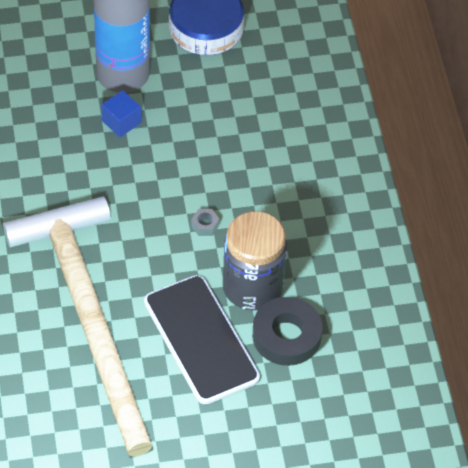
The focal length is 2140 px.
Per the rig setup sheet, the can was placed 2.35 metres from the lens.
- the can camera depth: 2.35 metres
